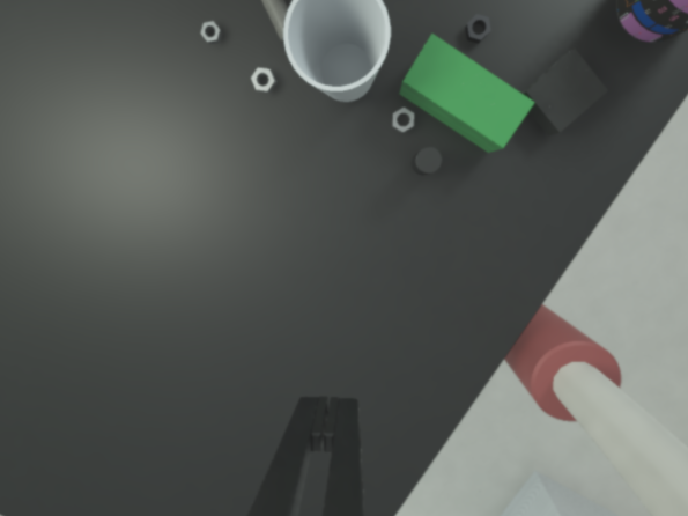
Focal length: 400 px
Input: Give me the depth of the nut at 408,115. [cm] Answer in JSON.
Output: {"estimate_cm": 37.7}
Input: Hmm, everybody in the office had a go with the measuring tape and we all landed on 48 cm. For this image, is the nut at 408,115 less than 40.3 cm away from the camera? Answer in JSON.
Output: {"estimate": false}
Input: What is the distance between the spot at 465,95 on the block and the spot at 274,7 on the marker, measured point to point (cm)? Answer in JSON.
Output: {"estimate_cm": 24}
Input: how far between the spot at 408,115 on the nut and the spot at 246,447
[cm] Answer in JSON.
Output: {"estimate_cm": 52}
